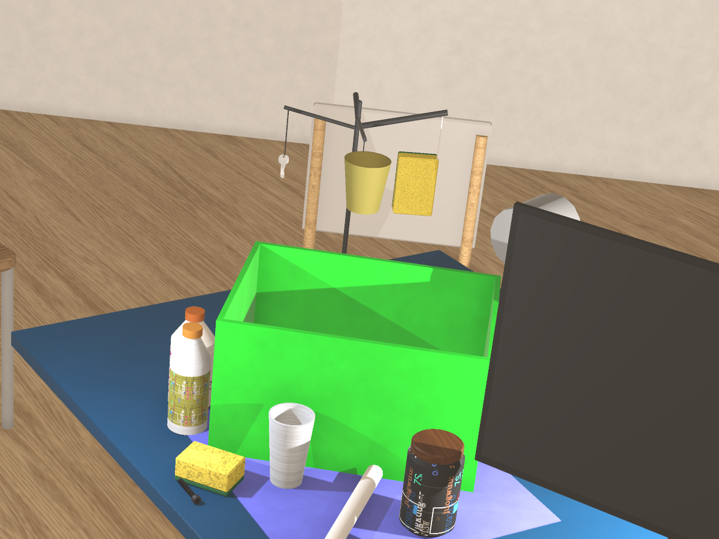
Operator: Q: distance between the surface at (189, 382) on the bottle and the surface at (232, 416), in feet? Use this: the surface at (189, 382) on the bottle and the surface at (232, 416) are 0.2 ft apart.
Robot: 0.2
